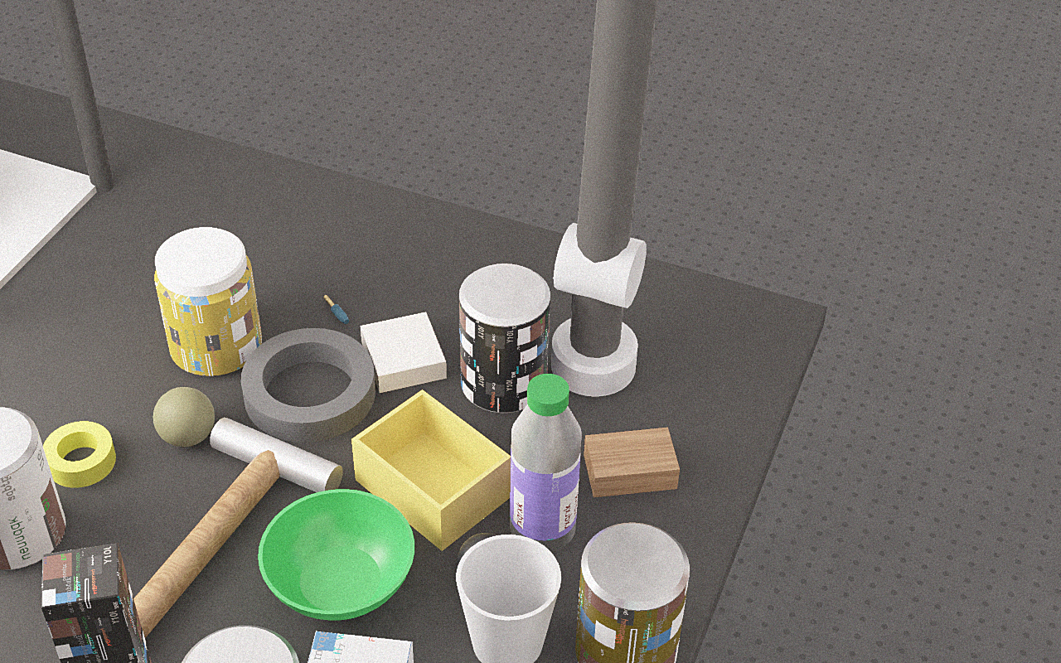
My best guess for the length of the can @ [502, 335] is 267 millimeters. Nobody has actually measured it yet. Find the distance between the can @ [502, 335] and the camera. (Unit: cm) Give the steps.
True span ≈ 12.5 cm
Edges: (504, 263), (504, 412)
Span in pixels = 412 − 263 = 149 px
Focal length ≈ 1500 px
Distance from the camera = focal length × true span / span in pixels = 1500 × 12.5 / 149 = 125.8 cm
